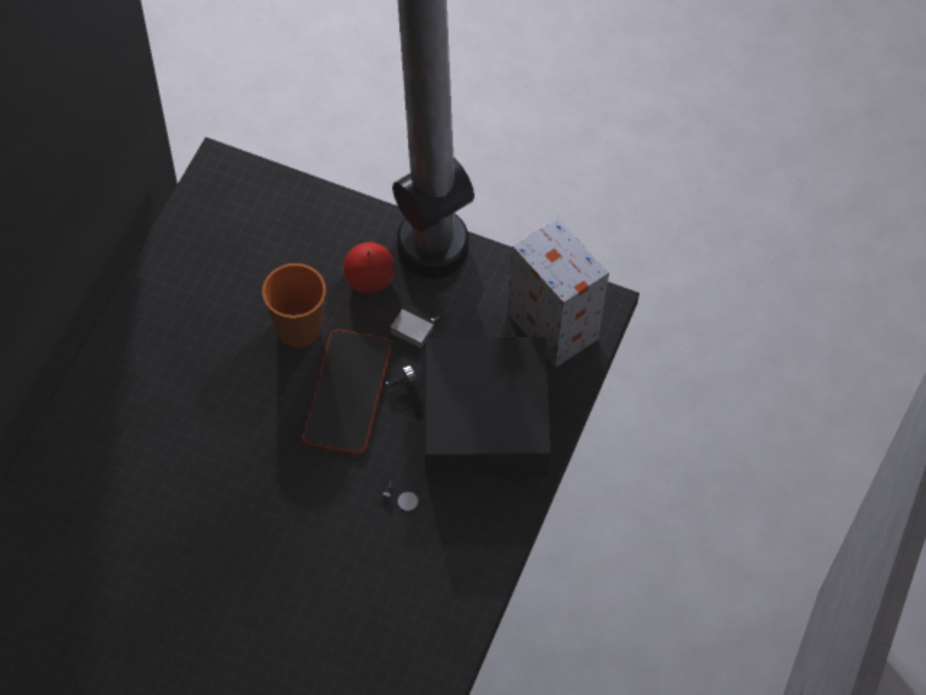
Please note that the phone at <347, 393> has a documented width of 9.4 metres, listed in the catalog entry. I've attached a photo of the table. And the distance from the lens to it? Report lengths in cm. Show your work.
9.4 metres can't be right, so I'll go by the picture.
Physical size ≈ 7.7 cm
Opposite edges: (317, 384), (378, 400)
Size in the image = sqrt((378 - 317)^2 + (400 - 384)^2) = 63 px
Focal length ≈ 1890 px
Depth = focal length * physical size / size in the image = 1890 * 7.7 / 63 = 231.0 cm
